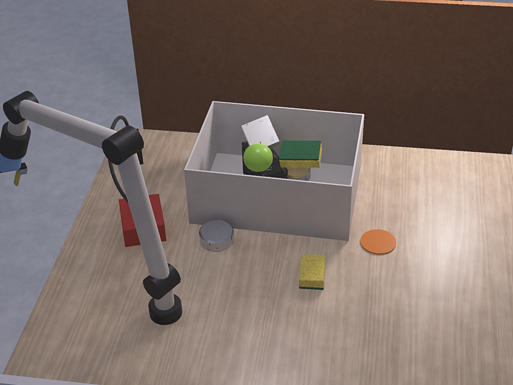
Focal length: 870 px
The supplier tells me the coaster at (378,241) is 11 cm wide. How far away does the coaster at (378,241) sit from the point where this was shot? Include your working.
Actual size = 11.0 cm (your figure)
Edge pixels: (360, 241), (396, 241)
Size in the image = 396 - 360 = 36 px
Depth = focal length * actual size / size in the image = 870 * 11.0 / 36 = 265.8 cm
